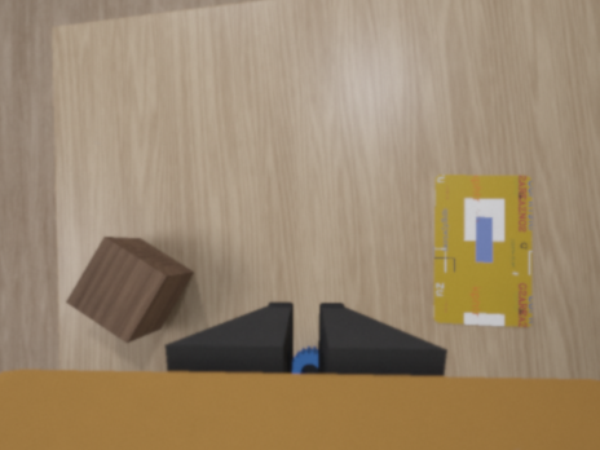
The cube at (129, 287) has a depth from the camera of 23.9 cm.
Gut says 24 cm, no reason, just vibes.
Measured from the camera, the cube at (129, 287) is 23.9 cm away.
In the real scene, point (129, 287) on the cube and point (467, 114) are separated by 21.5 cm, point to point.
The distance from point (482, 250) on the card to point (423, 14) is 14.6 cm.
